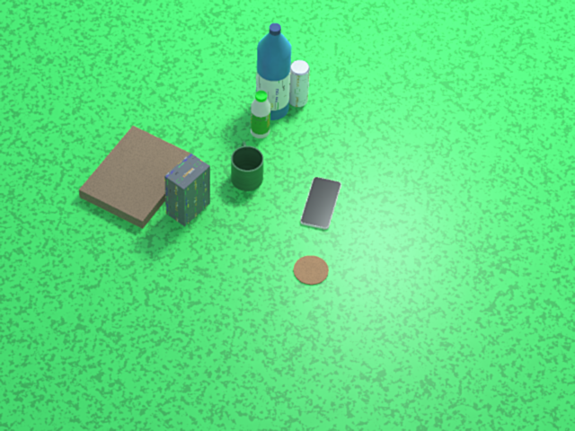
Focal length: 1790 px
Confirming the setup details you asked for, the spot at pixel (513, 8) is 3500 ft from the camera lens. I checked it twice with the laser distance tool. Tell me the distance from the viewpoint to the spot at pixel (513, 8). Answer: Roughly 16.4 ft. The 3500 ft figure must have the wrong number or unit.
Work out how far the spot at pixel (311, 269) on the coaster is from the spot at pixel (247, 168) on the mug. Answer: 1.2 ft.
